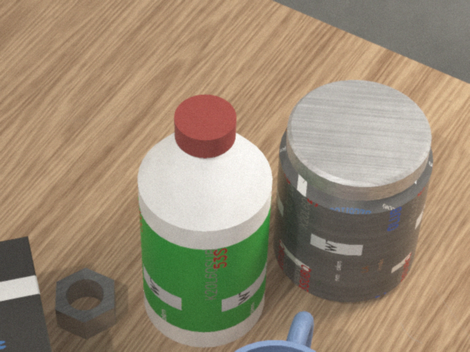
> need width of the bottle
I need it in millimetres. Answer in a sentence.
The true width of the bottle is 66 mm.
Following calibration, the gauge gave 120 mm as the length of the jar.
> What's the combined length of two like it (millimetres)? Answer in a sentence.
That would be 240 mm.
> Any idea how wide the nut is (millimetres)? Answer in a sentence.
Measured across, the nut comes to 32 mm.
